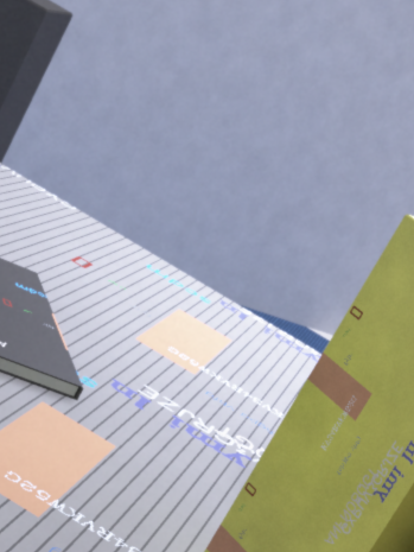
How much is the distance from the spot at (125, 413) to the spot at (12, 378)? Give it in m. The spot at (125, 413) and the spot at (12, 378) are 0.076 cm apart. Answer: It looks closer to 0.076 m, so I'd double-check that 0.076 cm.
